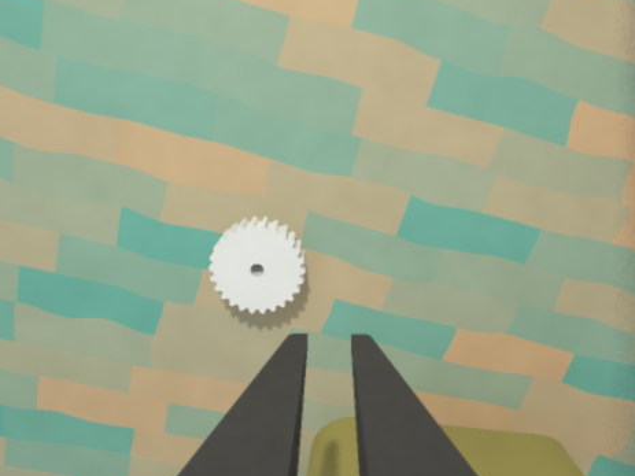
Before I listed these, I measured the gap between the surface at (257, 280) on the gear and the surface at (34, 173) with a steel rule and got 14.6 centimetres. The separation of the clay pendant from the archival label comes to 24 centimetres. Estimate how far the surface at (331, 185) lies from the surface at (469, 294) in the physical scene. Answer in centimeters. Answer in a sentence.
I get 11.8 centimetres.

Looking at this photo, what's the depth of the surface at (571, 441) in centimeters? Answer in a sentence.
The depth is 31.1 centimetres.

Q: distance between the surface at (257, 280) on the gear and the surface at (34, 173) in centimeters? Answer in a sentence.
You said it's 14.6 centimetres.

